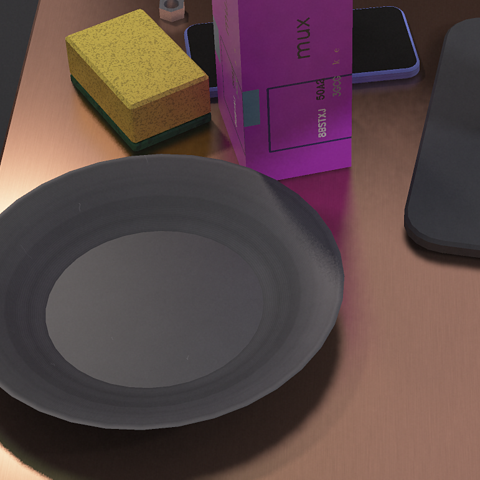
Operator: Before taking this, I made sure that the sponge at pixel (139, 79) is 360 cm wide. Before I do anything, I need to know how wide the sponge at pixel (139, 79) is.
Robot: I think there's been a mix-up: it looks like 6.4 cm, not 360 cm.
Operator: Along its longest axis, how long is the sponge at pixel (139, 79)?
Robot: Roughly 9.2 cm
